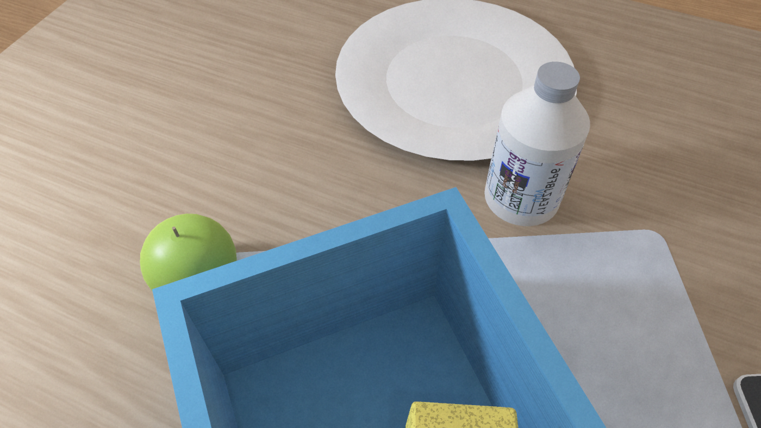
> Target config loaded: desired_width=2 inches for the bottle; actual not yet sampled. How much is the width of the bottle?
I'd estimate 2.6 inches.
